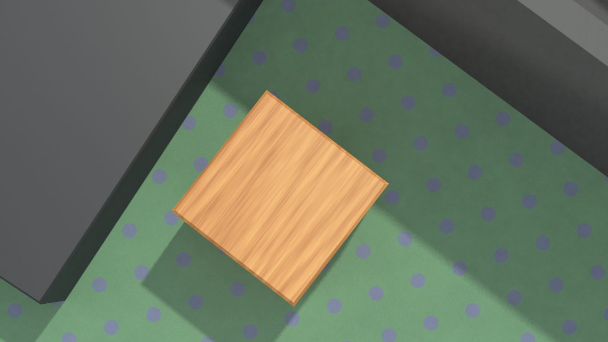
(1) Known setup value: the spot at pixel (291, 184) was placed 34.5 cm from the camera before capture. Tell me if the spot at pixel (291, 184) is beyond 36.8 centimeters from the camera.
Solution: No.
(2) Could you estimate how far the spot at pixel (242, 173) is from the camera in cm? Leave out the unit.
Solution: 34.5
